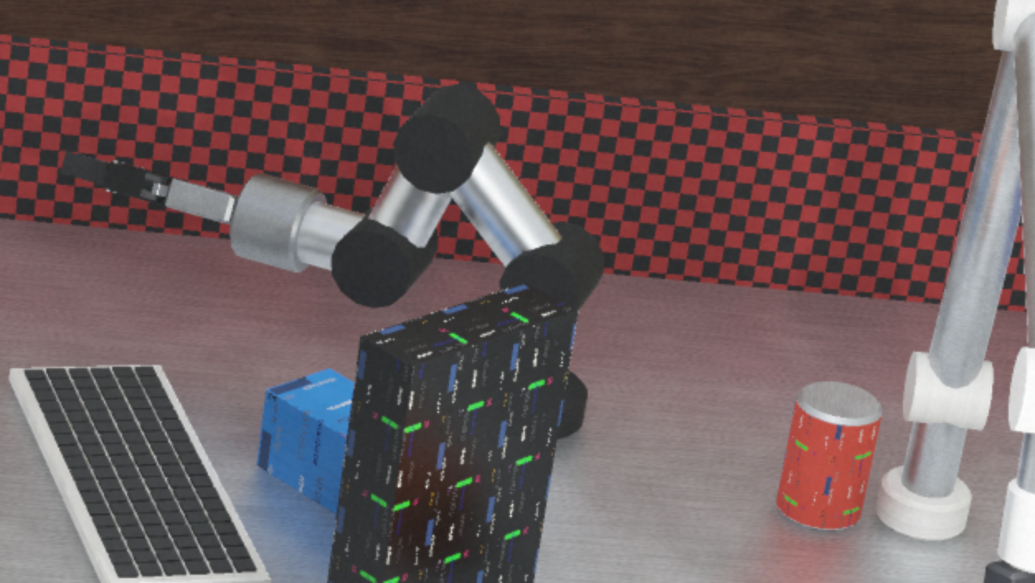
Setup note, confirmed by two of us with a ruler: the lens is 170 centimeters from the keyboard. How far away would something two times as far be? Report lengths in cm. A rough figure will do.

Going by the figure you gave, it's 340 centimeters.

